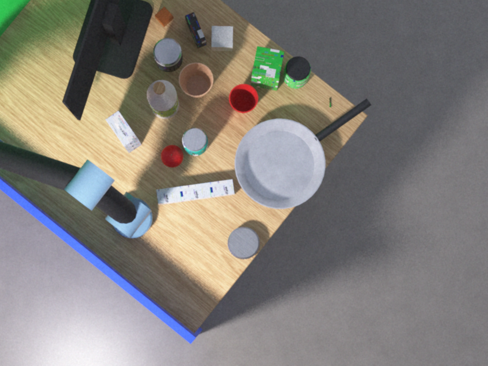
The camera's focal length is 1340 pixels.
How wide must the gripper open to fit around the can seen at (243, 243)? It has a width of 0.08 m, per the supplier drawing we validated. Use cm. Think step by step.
Physical size = 8.0 cm (your figure)
There's nothing to calculate: the width is 8.0 cm.
